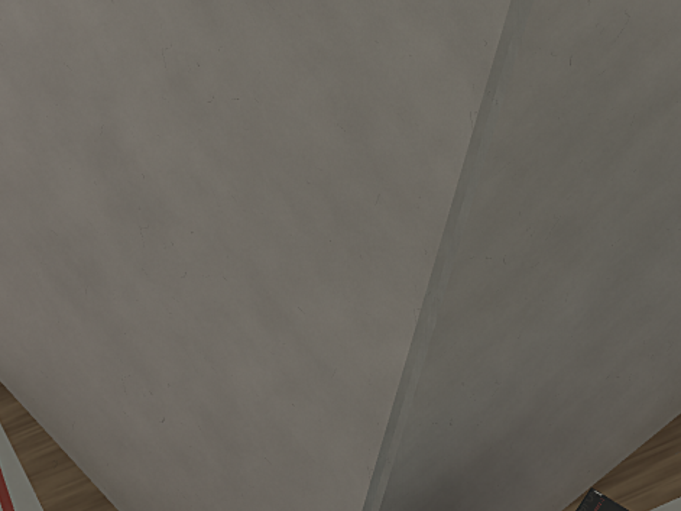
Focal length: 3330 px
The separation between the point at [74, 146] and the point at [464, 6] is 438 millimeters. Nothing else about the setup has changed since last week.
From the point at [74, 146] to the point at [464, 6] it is 438 millimeters.
